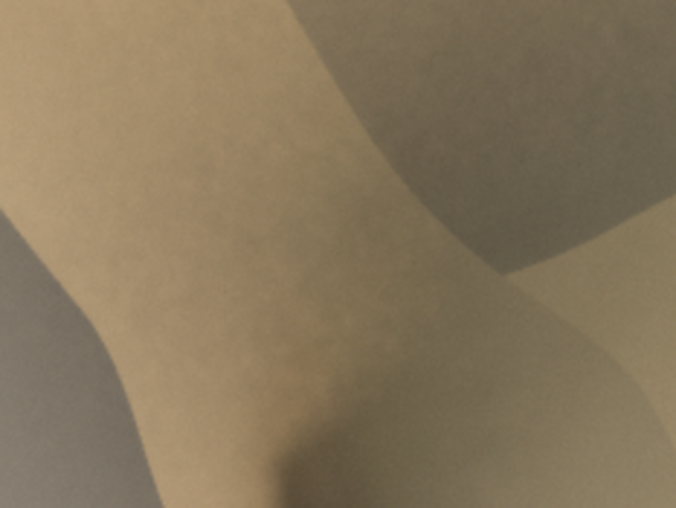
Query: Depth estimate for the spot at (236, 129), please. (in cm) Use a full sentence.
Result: The range from the camera to the spot at (236, 129) is 7.3 centimeters.
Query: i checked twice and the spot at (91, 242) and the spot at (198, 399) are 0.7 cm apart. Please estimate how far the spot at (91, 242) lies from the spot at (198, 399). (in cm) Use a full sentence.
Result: A straight line from the spot at (91, 242) to the spot at (198, 399) would be 0.7 centimeters long.
